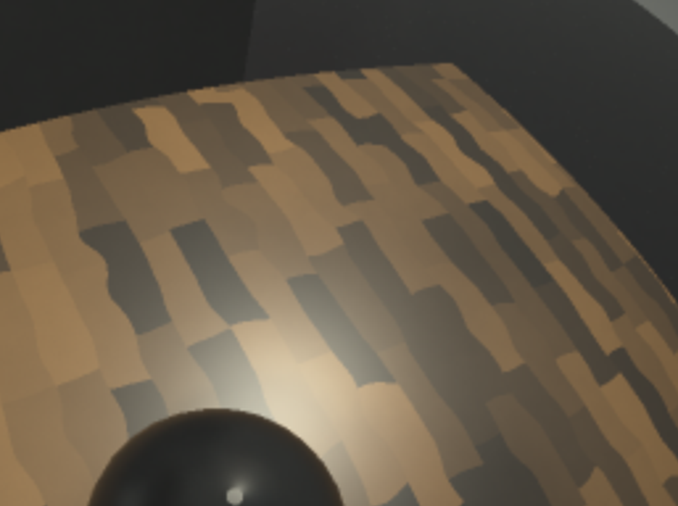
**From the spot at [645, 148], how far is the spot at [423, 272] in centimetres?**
Straight line: 234.1 cm.

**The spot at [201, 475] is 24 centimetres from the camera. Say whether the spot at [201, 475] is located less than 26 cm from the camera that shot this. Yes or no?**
Yes

